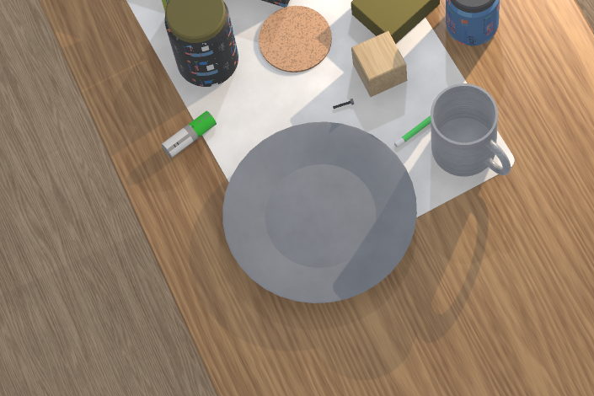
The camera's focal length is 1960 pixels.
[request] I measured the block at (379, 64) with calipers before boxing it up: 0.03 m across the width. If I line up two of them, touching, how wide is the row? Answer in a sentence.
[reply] It works out to 0.06 m.
